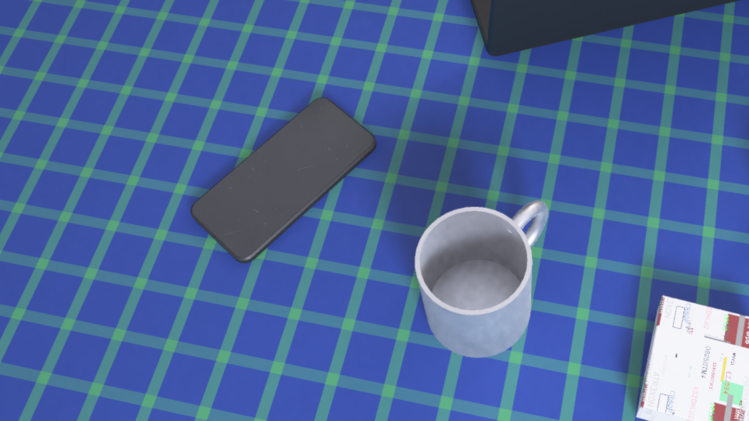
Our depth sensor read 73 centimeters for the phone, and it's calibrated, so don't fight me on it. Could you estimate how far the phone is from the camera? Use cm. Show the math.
Depth = 73.0 cm (given)
So the depth is 73.0 cm.
